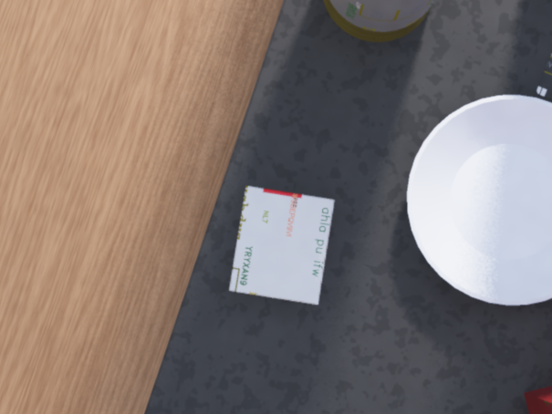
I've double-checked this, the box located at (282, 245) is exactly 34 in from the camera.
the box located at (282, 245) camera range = 34 in.
